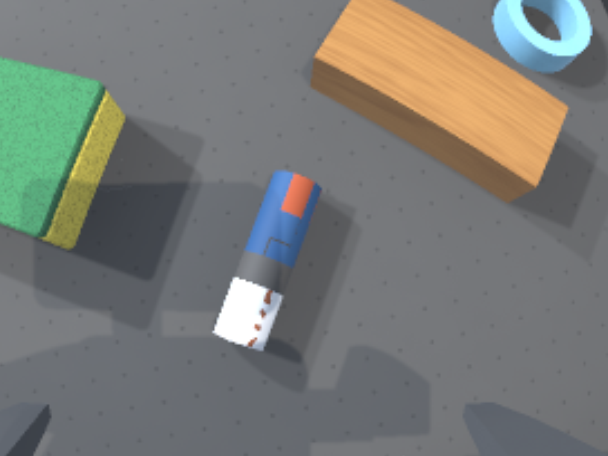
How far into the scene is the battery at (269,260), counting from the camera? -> 8.1 inches
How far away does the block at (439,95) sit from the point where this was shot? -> 8.4 inches
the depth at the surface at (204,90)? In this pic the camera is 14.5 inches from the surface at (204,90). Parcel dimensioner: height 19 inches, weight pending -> 14.5 inches
